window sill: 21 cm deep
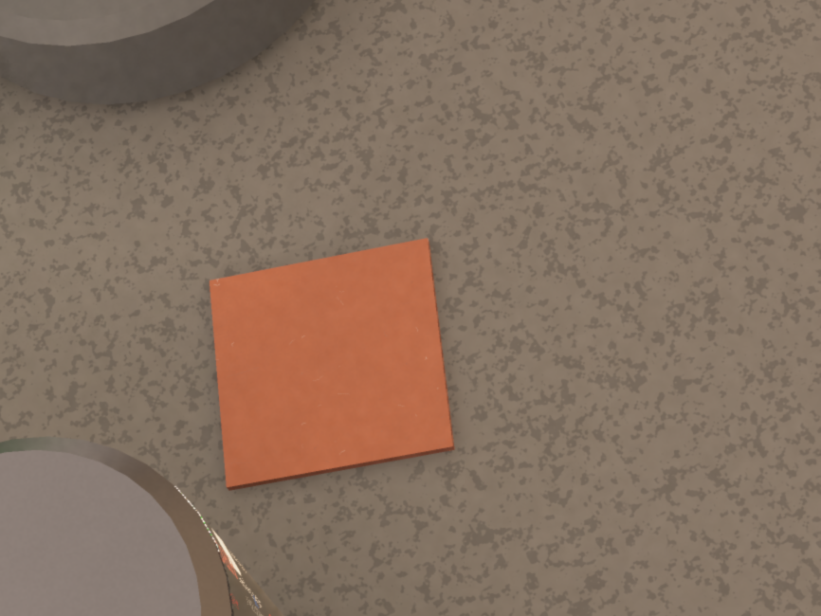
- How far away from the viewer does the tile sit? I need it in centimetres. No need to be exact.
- 58 cm.
